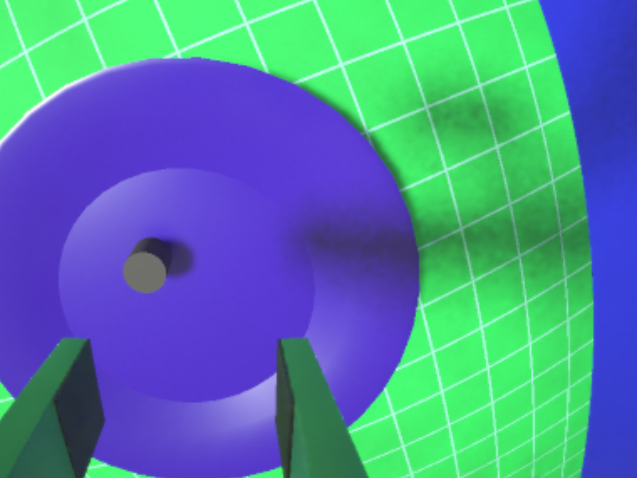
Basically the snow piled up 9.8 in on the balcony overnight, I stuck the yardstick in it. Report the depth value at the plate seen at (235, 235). About 7.9 in
